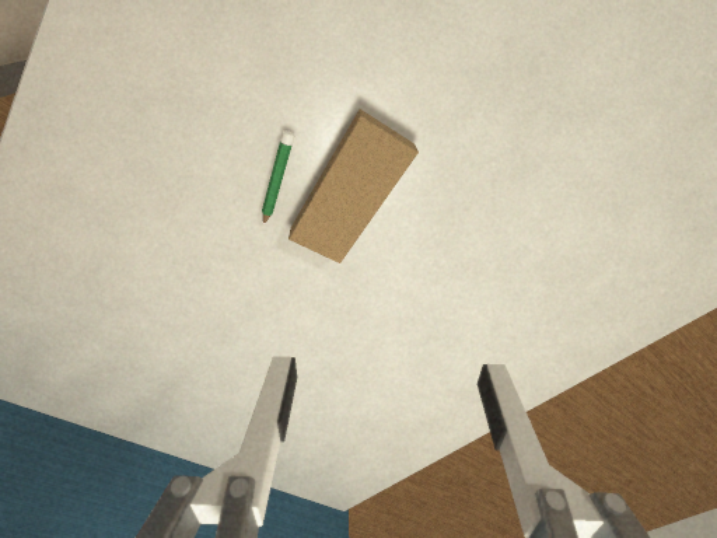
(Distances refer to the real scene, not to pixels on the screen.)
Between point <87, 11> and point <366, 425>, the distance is 57.6 cm.
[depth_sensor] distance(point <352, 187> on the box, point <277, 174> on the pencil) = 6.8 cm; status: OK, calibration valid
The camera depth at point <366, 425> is 59.9 cm.
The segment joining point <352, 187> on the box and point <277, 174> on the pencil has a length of 6.8 cm.
